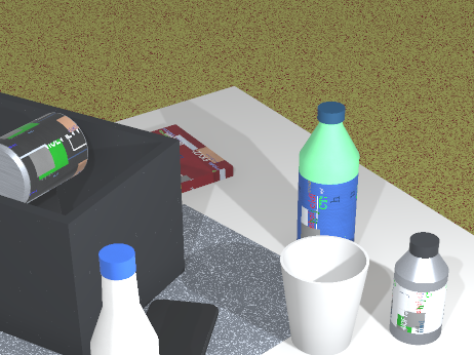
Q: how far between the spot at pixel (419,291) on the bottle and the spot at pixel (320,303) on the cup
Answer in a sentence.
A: The spot at pixel (419,291) on the bottle and the spot at pixel (320,303) on the cup are 10.7 centimetres apart.
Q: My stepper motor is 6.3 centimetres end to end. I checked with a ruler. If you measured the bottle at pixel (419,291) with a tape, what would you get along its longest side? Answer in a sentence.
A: The overall length of the bottle at pixel (419,291) works out to 12.2 centimetres.
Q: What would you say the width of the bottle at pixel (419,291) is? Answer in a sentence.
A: In reality, the bottle at pixel (419,291) is 5.4 centimetres wide.
